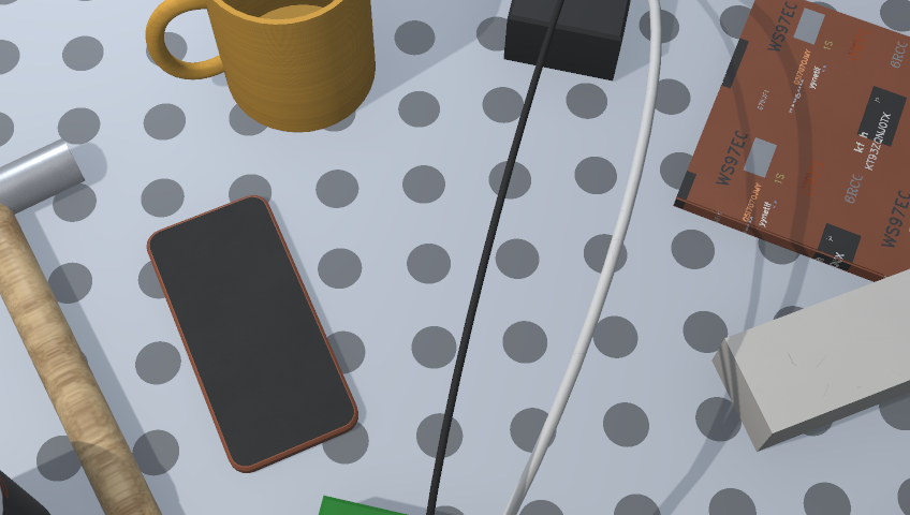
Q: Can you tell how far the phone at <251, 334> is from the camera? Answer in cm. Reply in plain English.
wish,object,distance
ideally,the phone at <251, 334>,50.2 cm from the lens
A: The camera is 70.5 cm from the phone at <251, 334>.
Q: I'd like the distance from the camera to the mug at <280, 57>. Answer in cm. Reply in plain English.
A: Roughly 69 cm.
